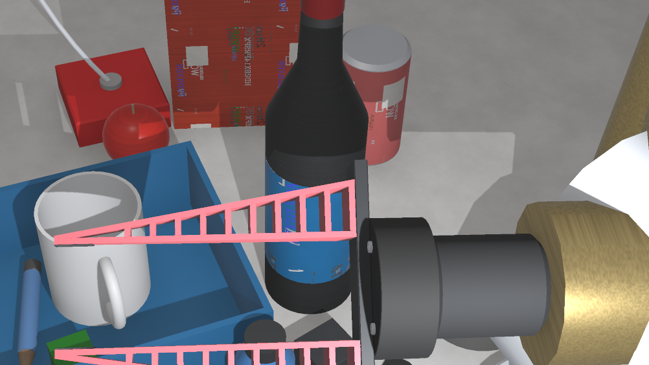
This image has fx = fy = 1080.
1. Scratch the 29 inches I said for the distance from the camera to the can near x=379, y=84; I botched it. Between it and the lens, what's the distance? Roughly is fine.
about 38 inches
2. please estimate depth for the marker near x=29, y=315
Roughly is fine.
about 34 inches
